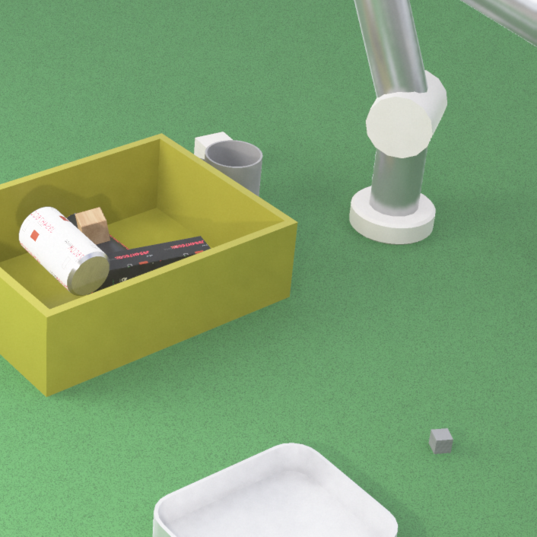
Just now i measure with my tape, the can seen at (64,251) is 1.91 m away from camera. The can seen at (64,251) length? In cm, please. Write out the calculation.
Depth = 191.0 cm (your figure)
Edges: (28, 216), (100, 285)
Size in the image = sqrt((100 - 28)^2 + (285 - 216)^2) = 100 px
Focal length ≈ 1480 px
Actual size = depth * size in the image / focal length = 191.0 * 100 / 1480 = 12.9 cm
